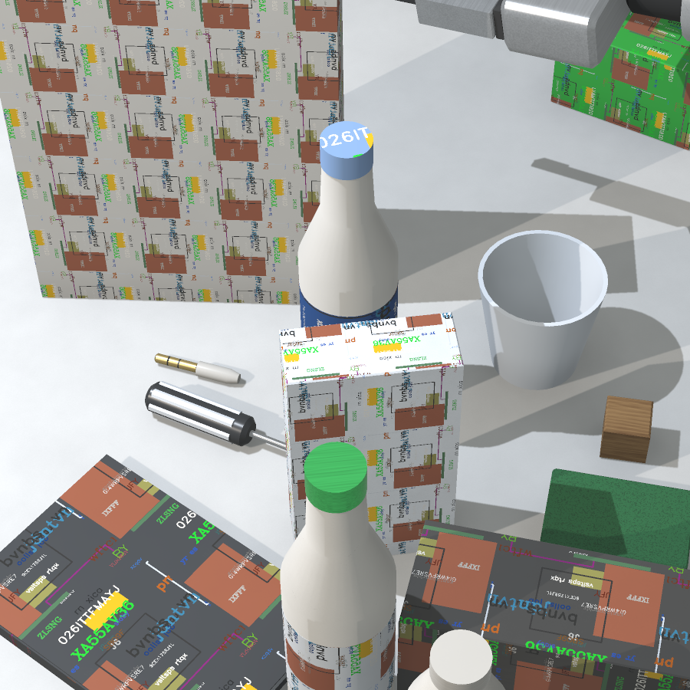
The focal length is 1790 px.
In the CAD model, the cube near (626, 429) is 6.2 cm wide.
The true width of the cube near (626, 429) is 6.2 cm.
